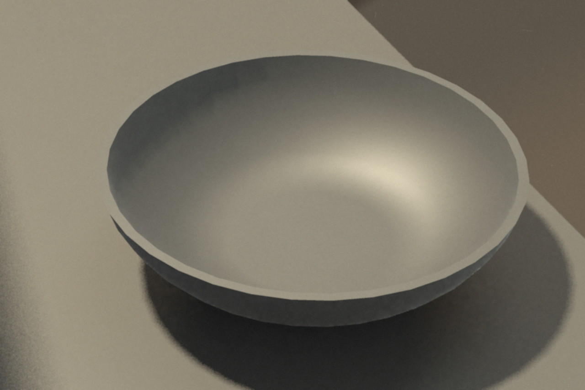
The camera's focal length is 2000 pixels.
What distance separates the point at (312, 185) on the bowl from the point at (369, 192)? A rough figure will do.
Approximately 2 cm

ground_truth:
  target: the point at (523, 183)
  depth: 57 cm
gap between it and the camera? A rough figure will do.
57 cm

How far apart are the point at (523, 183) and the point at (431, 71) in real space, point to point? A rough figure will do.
Approximately 178 cm

